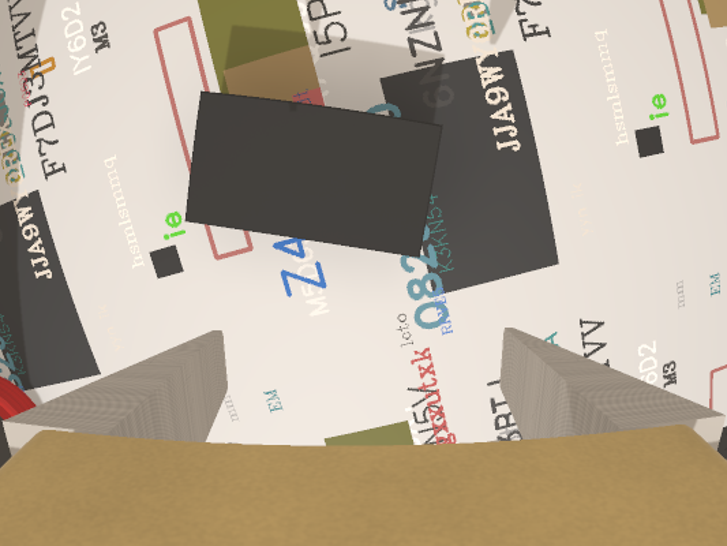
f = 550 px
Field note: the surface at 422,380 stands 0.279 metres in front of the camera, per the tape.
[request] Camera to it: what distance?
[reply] 0.279 metres
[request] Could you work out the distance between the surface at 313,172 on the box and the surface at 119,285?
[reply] around 0.128 metres
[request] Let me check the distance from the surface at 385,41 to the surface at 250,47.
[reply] around 0.064 metres
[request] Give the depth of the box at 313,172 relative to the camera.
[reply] around 0.217 metres
